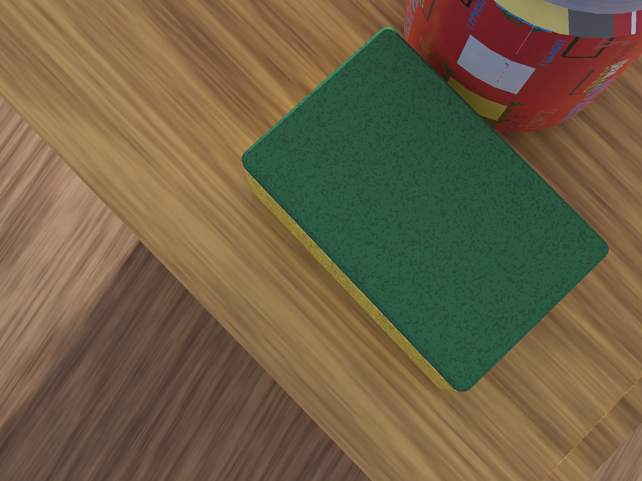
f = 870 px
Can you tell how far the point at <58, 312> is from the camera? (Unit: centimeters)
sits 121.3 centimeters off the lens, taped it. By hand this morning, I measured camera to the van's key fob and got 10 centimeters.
121.3 centimeters
